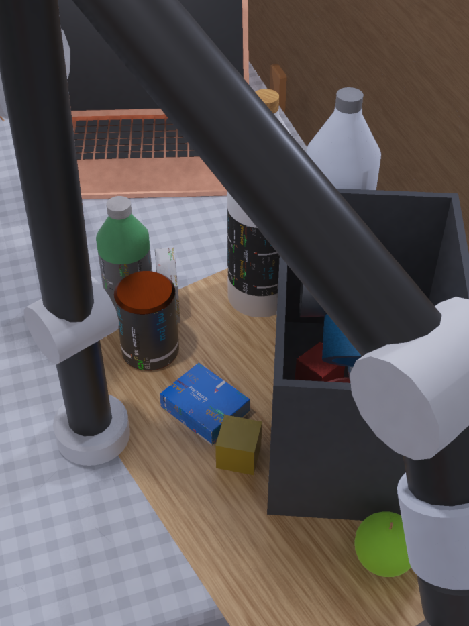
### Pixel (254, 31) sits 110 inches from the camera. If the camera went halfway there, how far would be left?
55 inches.

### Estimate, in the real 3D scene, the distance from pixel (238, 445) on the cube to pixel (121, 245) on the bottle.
13.7 inches.

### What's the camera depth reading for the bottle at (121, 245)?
50.7 inches.

